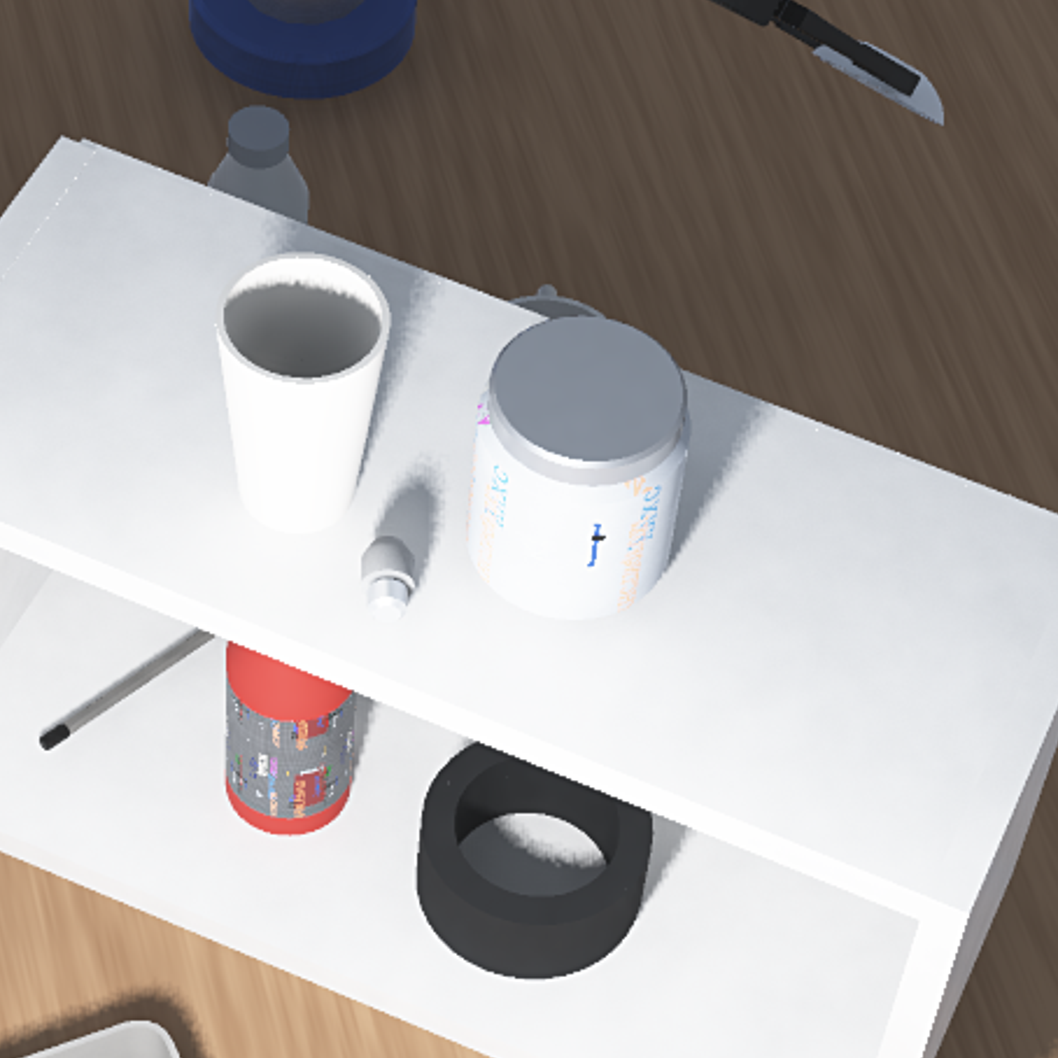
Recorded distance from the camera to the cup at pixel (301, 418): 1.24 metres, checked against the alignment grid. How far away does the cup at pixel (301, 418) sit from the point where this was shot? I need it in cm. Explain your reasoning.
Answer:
Depth = 124.0 cm (your figure)
There's nothing to calculate: the depth is 124.0 cm.
